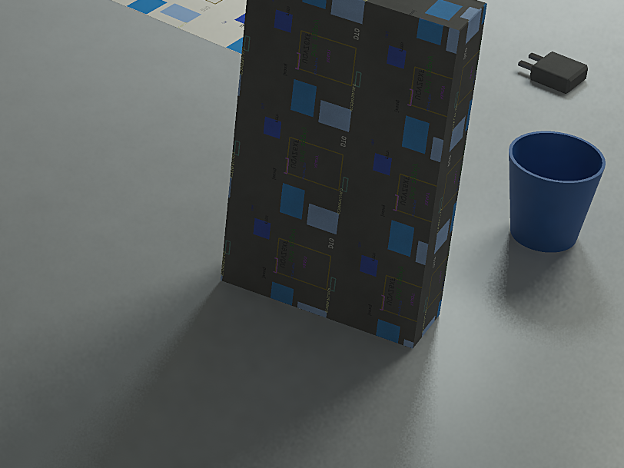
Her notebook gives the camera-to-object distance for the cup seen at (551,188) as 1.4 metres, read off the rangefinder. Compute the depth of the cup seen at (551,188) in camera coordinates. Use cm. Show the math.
Depth ≈ 140.0 cm (your figure)
Answer: 140.0 cm
